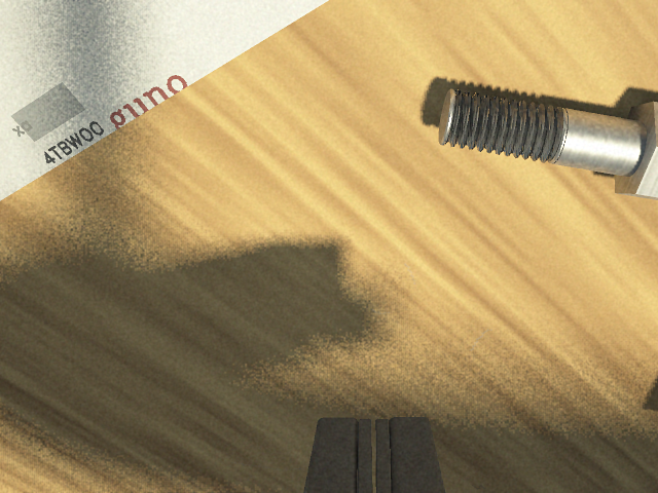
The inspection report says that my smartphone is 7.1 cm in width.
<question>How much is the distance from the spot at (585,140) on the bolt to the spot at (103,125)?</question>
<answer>I'd say 10 cm.</answer>
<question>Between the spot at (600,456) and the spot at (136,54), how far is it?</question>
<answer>Around 17 cm.</answer>
